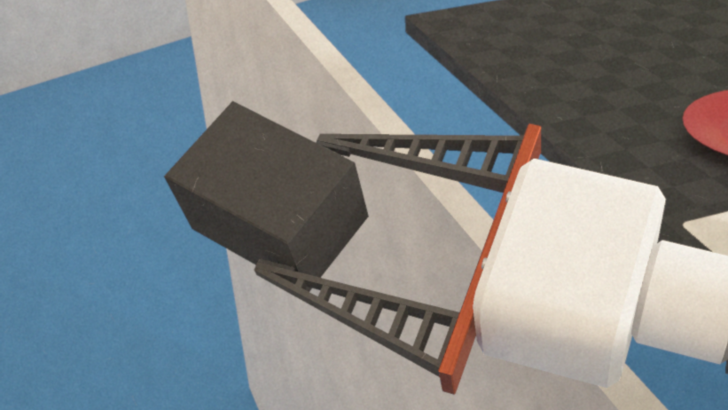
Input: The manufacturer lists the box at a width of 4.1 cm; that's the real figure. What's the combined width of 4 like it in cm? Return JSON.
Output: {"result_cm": 16.4}
